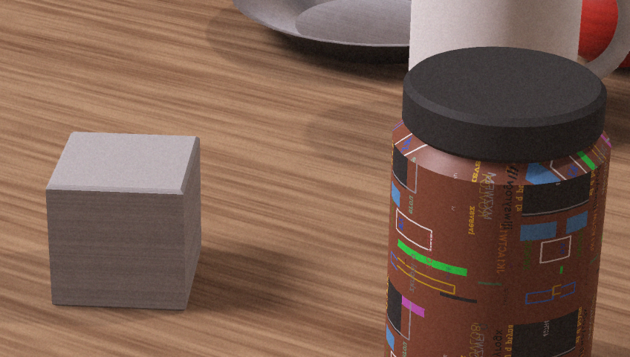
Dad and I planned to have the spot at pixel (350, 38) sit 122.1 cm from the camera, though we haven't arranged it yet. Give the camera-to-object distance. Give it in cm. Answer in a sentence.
It's about 90.3 cm away.
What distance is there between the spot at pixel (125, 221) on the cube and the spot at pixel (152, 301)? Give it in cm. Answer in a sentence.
That's roughly 3.4 cm.
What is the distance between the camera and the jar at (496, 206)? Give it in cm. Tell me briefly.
Close to 53 cm.
